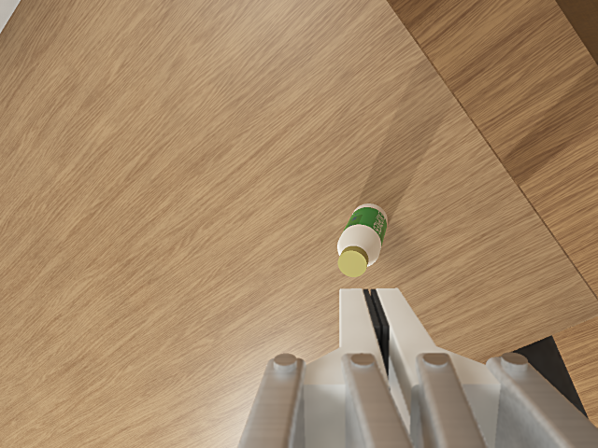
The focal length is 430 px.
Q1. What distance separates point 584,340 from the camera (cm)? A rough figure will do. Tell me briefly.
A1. The distance between the lens and point 584,340 is 149 cm.

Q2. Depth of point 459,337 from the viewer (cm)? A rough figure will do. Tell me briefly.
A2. In camera coordinates, point 459,337 has a depth of 58 cm.

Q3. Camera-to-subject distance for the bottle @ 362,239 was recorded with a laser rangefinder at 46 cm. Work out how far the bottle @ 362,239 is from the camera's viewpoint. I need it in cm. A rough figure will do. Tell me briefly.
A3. In camera coordinates, the bottle @ 362,239 has a depth of 46 cm.

